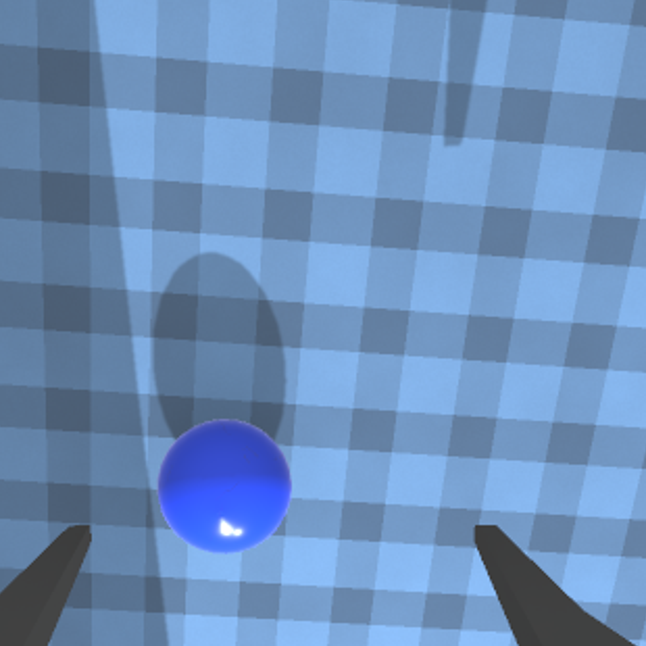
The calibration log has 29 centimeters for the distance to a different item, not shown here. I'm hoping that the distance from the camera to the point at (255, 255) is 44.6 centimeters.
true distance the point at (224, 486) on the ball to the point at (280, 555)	5.9 centimeters
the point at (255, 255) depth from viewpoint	22.9 centimeters
